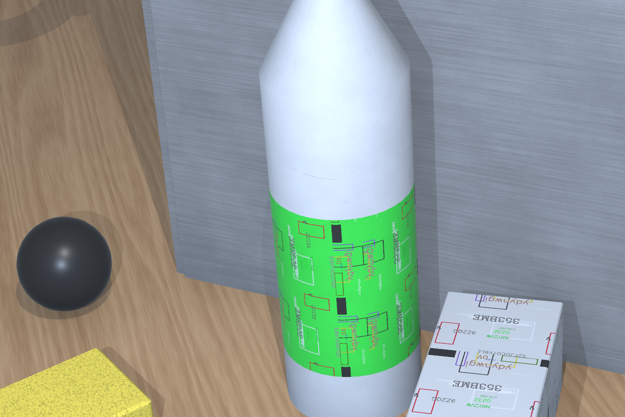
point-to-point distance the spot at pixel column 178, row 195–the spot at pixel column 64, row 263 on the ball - 3.7 in
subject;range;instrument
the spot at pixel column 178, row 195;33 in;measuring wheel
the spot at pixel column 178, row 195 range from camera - 33 in
